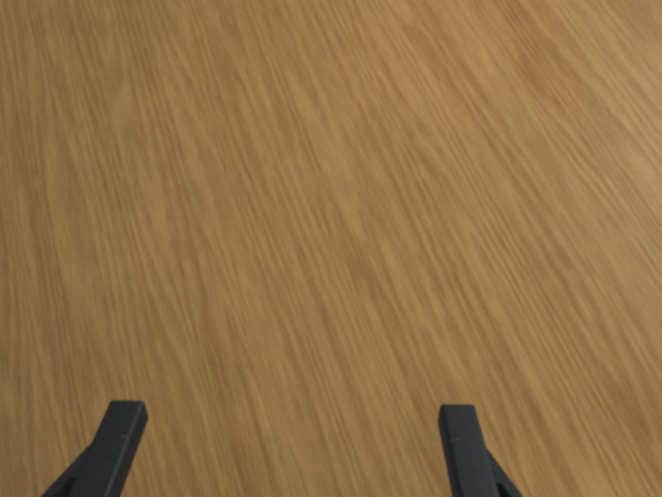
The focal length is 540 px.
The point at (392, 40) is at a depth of 32.8 centimeters.
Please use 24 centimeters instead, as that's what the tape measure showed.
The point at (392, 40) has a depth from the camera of 24 centimeters.
